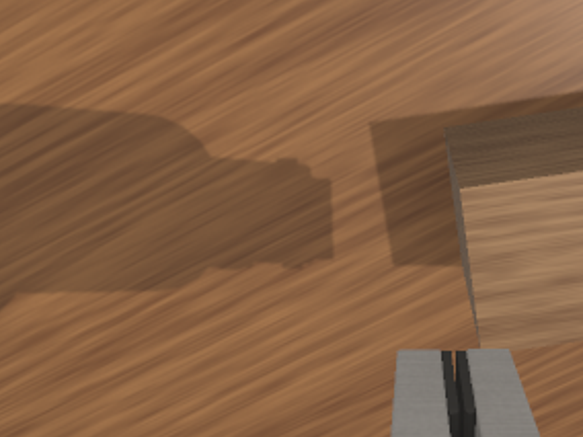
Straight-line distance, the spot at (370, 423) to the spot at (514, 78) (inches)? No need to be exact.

4 inches.

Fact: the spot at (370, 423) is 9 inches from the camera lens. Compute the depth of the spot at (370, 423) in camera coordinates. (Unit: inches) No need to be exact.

9 inches.

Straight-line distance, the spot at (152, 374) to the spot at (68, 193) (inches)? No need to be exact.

2 inches.

